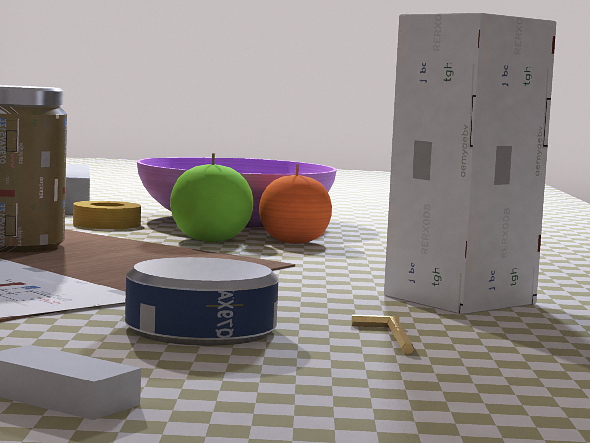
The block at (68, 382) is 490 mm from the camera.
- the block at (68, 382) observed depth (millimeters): 490
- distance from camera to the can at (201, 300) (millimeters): 620
